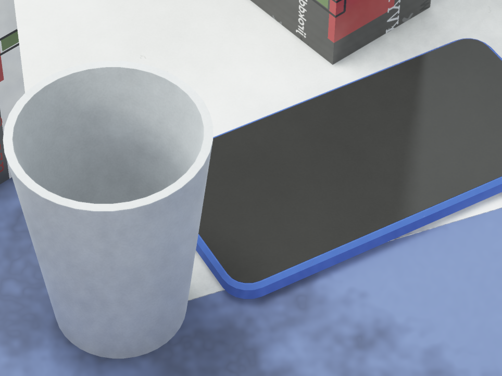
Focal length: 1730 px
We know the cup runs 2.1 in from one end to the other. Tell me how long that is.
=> The span of the cup along its longest direction is 2.1 in.
